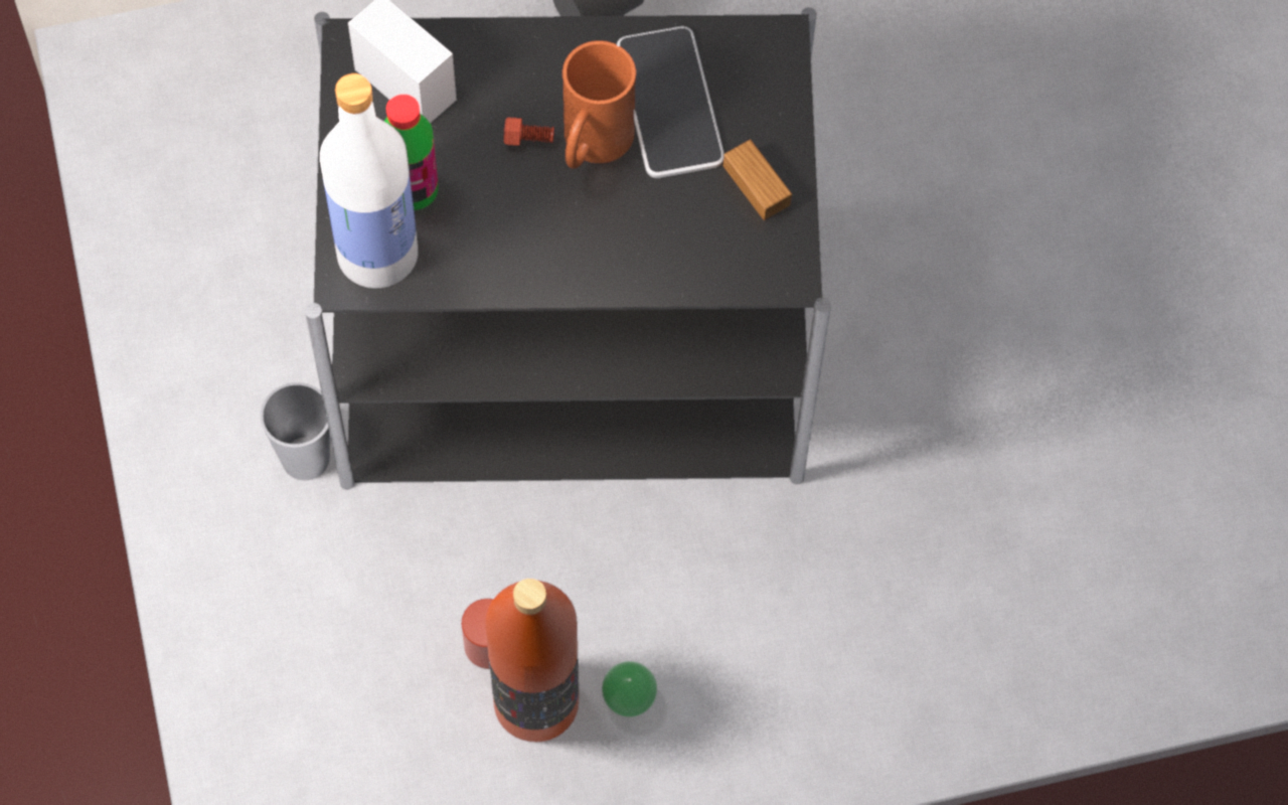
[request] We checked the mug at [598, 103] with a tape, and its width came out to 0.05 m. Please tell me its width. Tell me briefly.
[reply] The mug at [598, 103] measures 0.05 m across.
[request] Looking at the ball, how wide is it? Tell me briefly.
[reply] The width of the ball is 0.04 m.
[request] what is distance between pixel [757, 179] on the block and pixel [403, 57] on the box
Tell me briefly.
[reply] Between pixel [757, 179] on the block and pixel [403, 57] on the box, the distance is 0.27 m.
